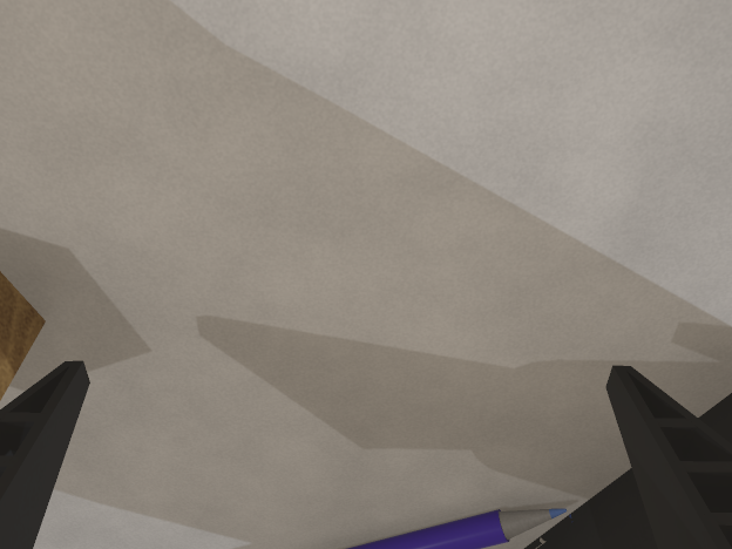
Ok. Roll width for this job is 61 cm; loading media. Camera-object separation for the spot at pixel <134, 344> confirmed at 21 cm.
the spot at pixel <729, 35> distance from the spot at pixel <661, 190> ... 4 cm
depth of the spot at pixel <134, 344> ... 21 cm
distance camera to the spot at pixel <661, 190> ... 18 cm
